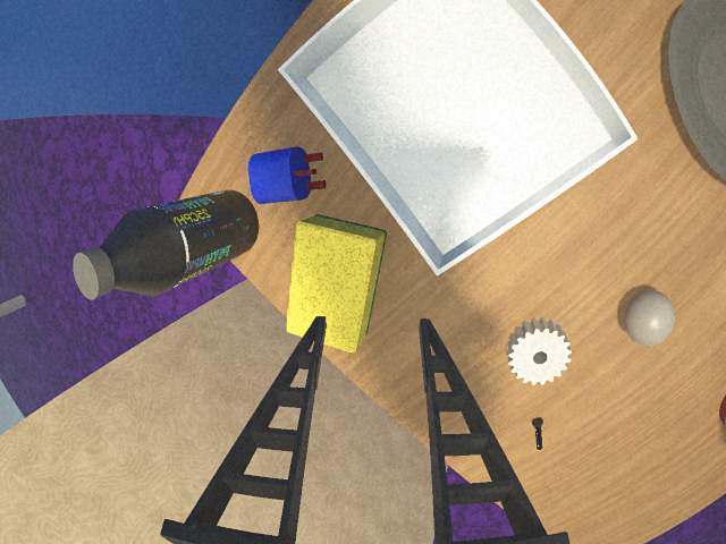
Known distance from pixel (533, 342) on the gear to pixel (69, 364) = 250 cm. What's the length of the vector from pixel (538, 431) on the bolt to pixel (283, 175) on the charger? 30.9 cm
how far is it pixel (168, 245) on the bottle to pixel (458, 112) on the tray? It comes to 21.7 cm.
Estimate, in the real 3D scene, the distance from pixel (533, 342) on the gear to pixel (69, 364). Straight line: 250 cm.
